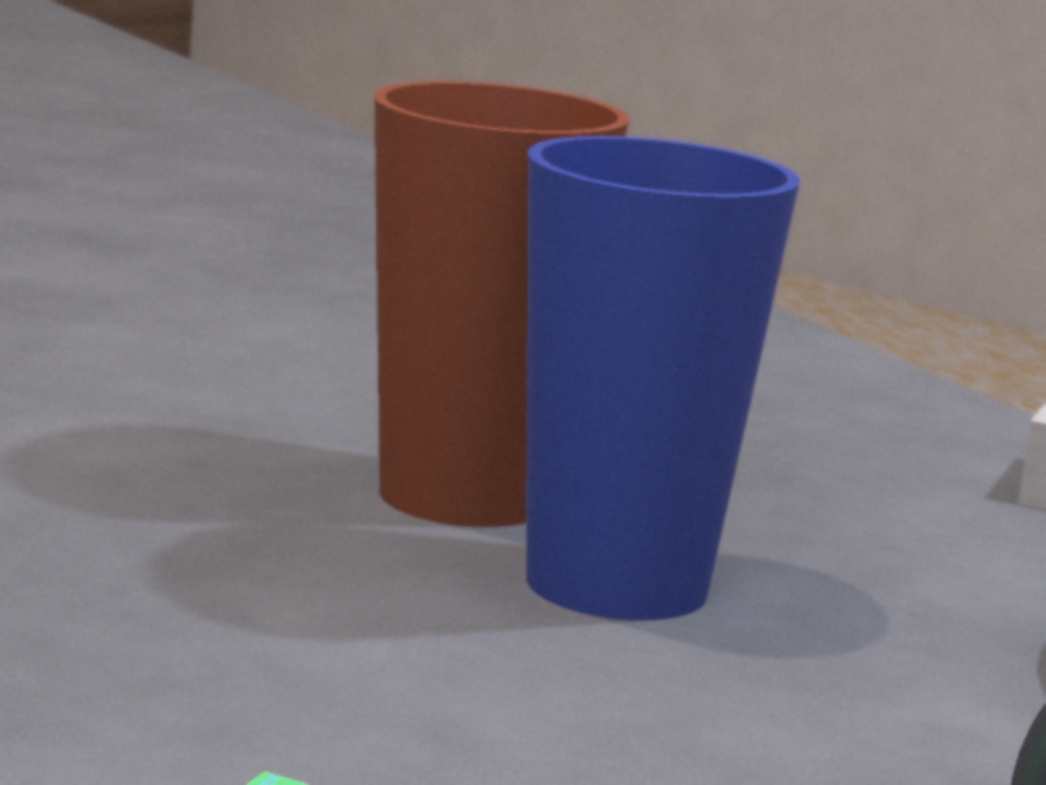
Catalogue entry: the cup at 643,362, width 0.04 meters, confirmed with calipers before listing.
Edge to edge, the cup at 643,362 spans 0.04 meters.
